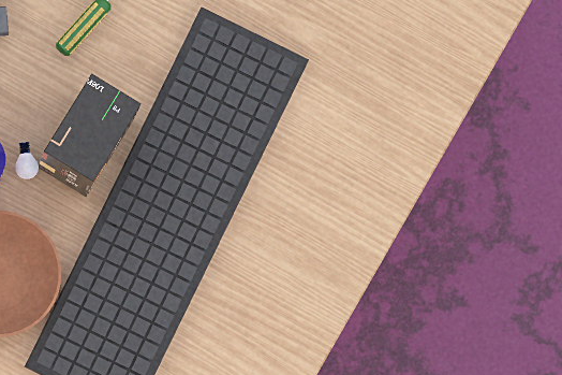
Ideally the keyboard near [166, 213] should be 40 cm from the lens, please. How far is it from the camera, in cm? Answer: 533
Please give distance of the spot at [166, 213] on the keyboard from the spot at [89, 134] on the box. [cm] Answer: 19
